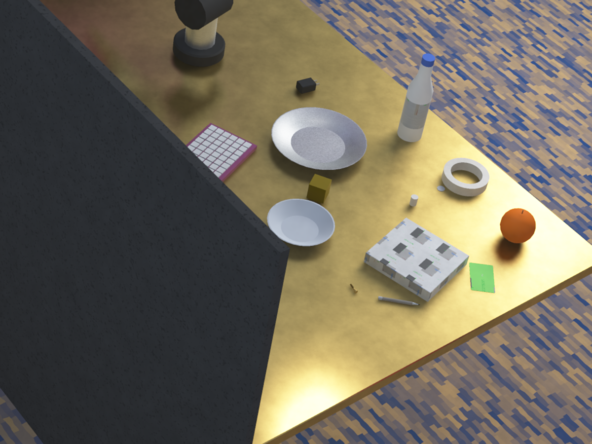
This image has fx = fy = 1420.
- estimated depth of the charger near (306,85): 3.49 meters.
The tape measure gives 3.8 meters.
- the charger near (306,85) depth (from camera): 3.8 meters.
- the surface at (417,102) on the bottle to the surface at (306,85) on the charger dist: 0.33 meters.
